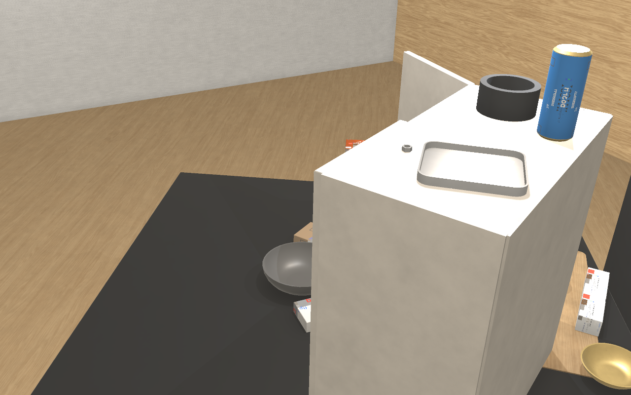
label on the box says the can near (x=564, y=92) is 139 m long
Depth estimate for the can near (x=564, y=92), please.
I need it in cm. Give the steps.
139 m can't be right, so I'll go by the picture.
Actual size ≈ 13.9 cm
Endpoints: (554, 140), (574, 44)
Size in the image = √((574 - 554)² + (140 - 44)²) = 98 px
Focal length ≈ 630 px
Depth = focal length · actual size / size in the image = 630 · 13.9 / 98 = 89.4 cm
